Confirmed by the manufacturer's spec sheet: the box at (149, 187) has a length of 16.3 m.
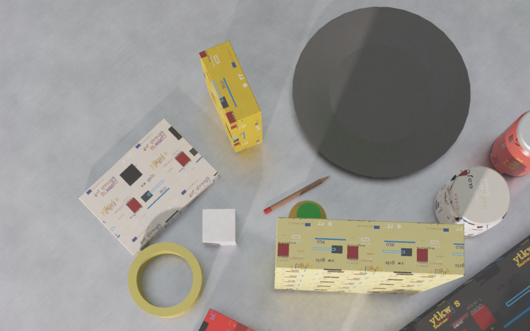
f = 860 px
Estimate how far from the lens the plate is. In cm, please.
124.3 centimeters
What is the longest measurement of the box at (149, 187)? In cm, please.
About 16.3 centimeters, going by the photo. Is 16.3 m a typo?
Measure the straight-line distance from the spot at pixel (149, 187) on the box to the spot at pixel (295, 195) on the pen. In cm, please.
20.4 centimeters
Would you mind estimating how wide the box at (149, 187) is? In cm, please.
11.6 centimeters
